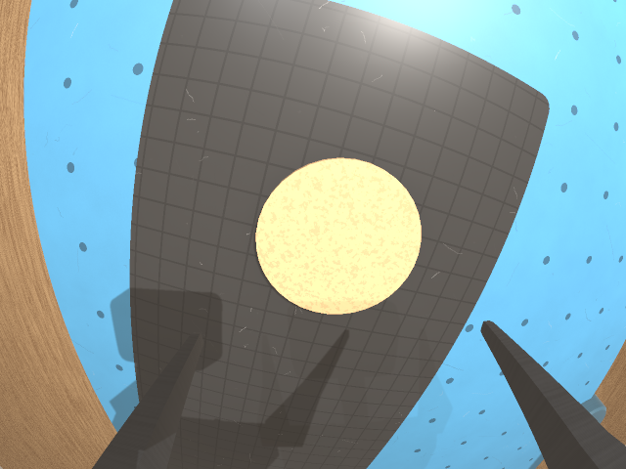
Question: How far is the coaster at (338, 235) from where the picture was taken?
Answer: Roughly 16.1 centimeters from the viewpoint.

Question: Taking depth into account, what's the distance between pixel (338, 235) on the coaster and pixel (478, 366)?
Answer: Approximately 15.7 centimeters.

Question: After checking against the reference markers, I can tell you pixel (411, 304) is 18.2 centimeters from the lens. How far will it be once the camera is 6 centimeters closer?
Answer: That comes to 12.2 centimeters.

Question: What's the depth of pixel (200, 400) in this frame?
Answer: The depth is 20.9 centimeters.

